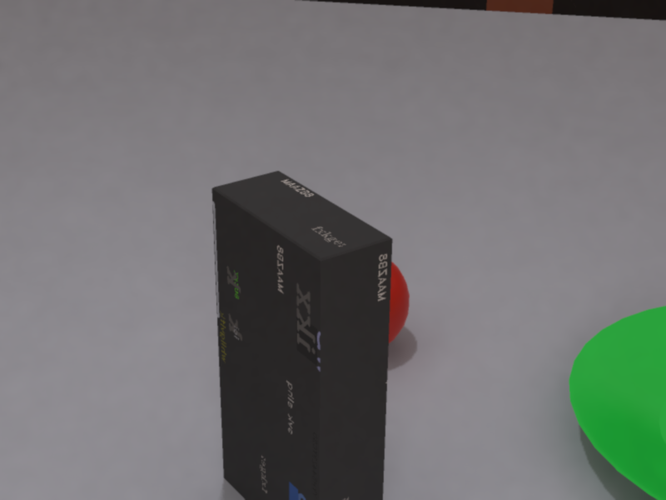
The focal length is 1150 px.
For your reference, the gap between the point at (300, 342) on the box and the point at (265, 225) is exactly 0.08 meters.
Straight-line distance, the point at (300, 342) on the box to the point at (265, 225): 0.08 meters.
